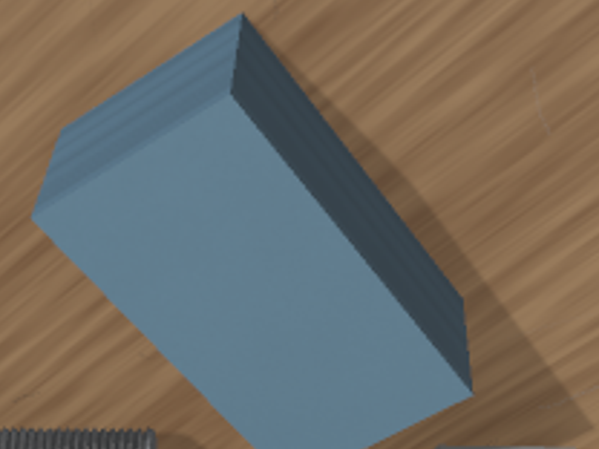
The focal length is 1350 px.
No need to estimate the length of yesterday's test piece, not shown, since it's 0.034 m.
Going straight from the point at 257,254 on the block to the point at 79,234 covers 0.02 m.
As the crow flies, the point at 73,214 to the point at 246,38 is 0.028 m.
